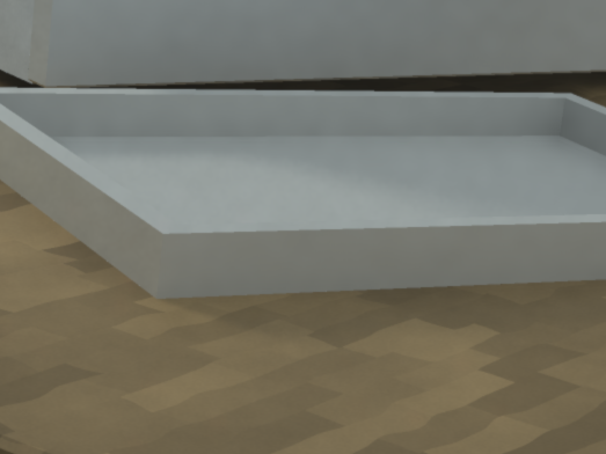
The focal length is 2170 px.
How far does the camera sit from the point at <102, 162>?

26.5 inches.

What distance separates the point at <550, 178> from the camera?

28.5 inches.

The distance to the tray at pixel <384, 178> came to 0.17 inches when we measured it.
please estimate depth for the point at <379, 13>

32.2 inches.

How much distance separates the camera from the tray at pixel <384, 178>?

That 0.17 inches doesn't fit this picture. I'd estimate 27.4 inches.

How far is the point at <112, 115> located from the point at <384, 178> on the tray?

3.6 inches.

